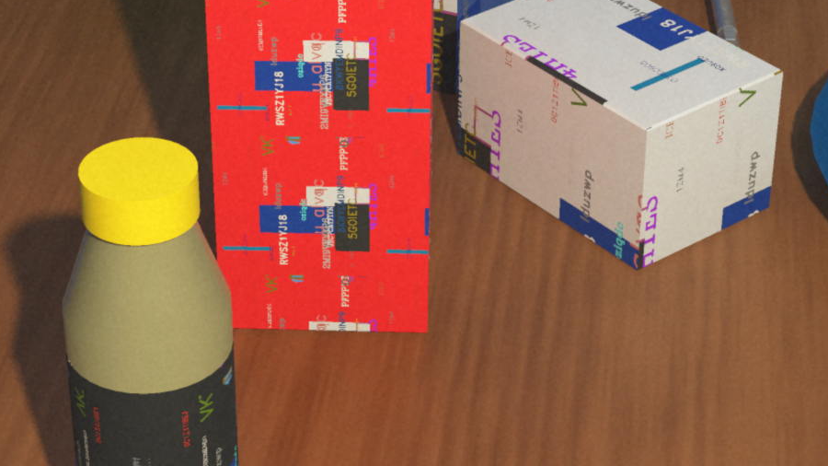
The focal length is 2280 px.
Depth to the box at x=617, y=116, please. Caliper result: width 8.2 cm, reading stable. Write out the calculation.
Actual size = 8.2 cm (given)
Edges: (559, 218), (669, 11)
Size in the image = sqrt((669 - 559)**2 + (218 - 11)**2) = 234 px
Depth = focal length * actual size / size in the image = 2280 * 8.2 / 234 = 79.9 cm
